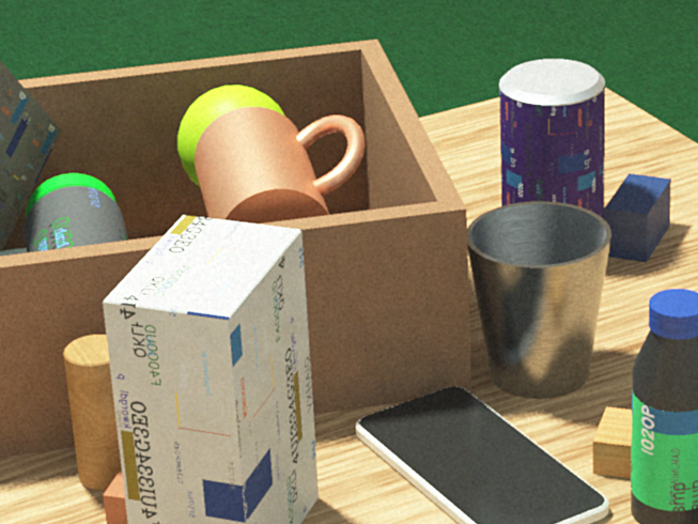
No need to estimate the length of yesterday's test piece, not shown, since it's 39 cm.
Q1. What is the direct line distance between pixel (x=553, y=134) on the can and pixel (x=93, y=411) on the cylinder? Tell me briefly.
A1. Close to 35.7 cm.

